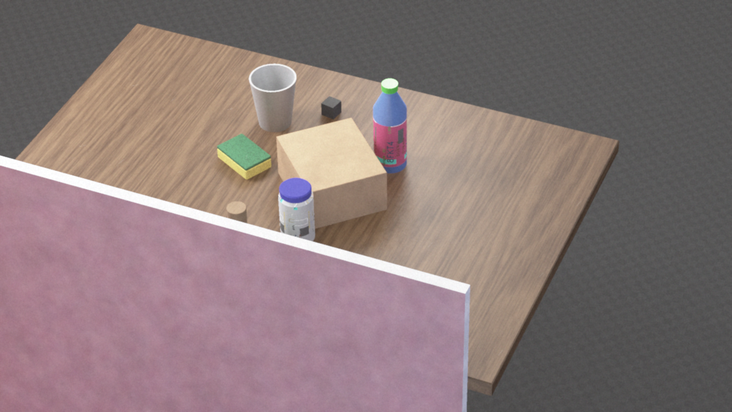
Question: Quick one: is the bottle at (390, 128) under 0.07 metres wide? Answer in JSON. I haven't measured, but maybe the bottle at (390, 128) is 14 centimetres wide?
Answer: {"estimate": true}

